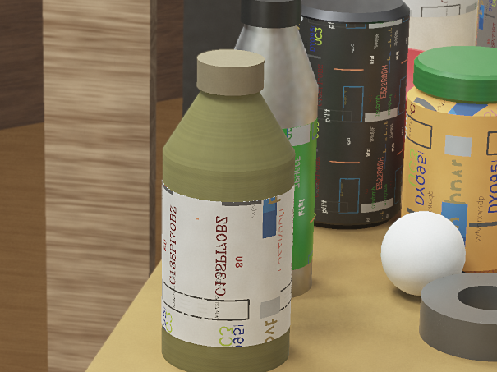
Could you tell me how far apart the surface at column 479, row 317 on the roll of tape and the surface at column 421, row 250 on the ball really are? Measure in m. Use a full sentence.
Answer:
From the surface at column 479, row 317 on the roll of tape to the surface at column 421, row 250 on the ball it is 0.063 m.
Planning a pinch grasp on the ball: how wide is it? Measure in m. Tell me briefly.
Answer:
The width of the ball is 0.042 m.
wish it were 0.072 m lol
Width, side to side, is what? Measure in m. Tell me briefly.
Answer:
The ball has a width of 0.042 m.
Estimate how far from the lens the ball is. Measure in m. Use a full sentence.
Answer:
Relative to the camera, the ball sits at a depth of 1.016 m.
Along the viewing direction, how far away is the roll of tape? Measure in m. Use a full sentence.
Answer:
Along the camera's viewing axis, the roll of tape is 0.967 m out.
